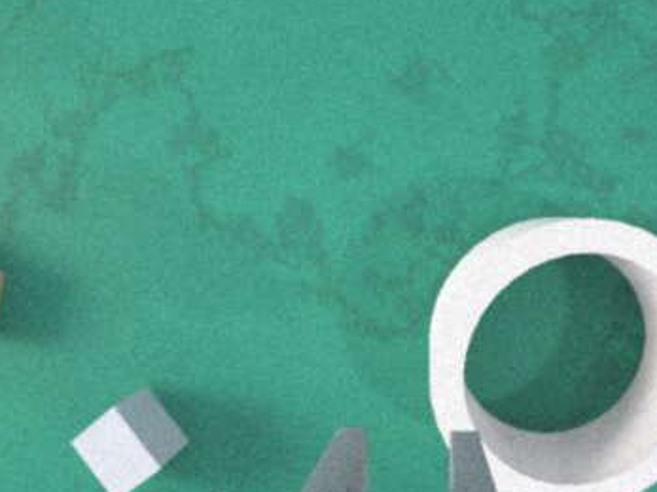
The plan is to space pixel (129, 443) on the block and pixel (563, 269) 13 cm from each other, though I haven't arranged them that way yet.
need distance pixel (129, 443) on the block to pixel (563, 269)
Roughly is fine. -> Roughly 18 cm in a straight line.
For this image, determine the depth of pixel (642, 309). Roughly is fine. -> Looks like 20 cm.
